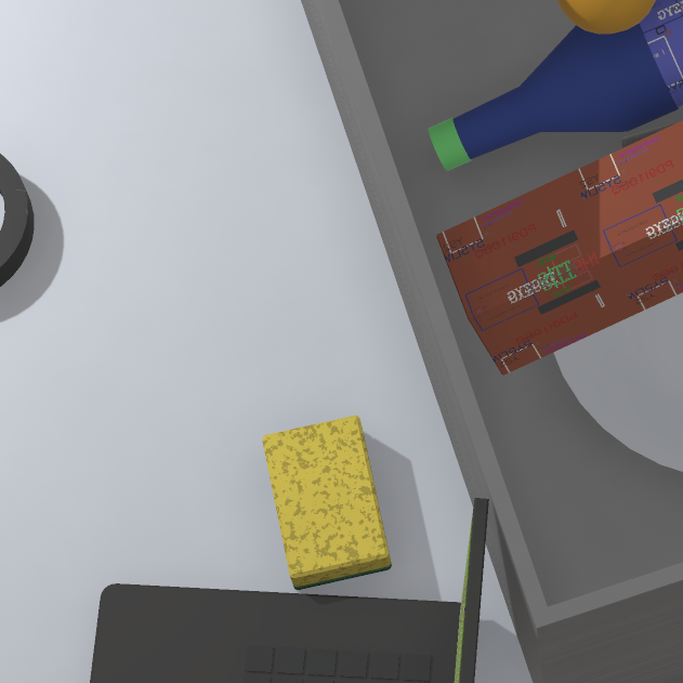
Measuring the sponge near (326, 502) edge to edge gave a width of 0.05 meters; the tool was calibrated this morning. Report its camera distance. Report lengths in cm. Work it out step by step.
True span = 5.0 cm (as stated)
Edge pixels: (277, 513), (374, 492)
Span in pixels = sqrt((374 - 277)^2 + (513 - 492)^2) = 99 px
Focal length ≈ 3520 px
Depth = focal length * true span / span in pixels = 3520 * 5.0 / 99 = 177.8 cm
